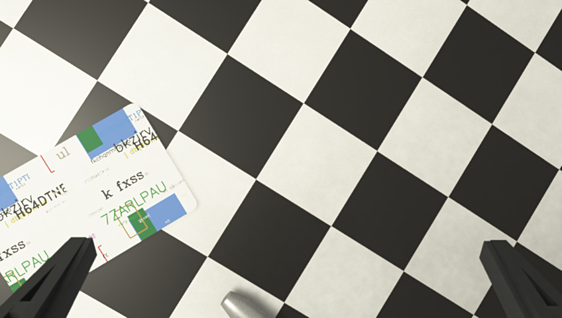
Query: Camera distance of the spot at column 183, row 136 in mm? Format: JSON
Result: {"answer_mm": 213}
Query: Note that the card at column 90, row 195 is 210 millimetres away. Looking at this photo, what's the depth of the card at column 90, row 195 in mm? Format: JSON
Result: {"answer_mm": 210}
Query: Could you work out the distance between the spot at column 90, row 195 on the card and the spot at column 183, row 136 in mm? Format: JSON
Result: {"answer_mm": 48}
